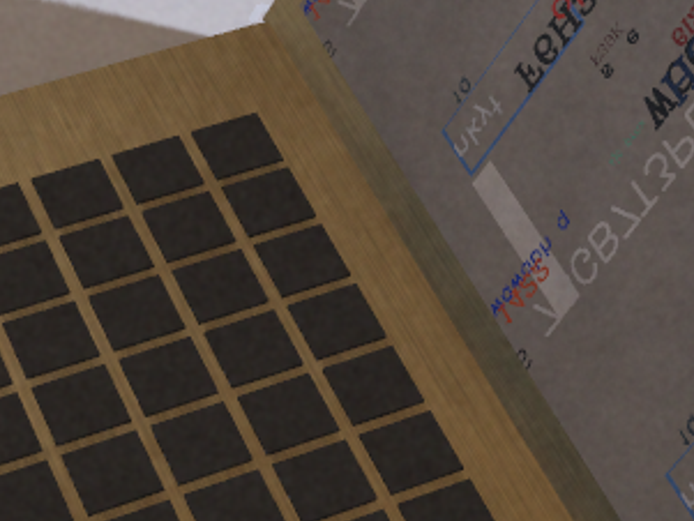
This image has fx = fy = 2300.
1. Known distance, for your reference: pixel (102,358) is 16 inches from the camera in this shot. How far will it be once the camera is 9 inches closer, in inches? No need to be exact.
7
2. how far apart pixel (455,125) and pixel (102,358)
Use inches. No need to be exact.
3
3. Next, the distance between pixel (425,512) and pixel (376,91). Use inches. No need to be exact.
4
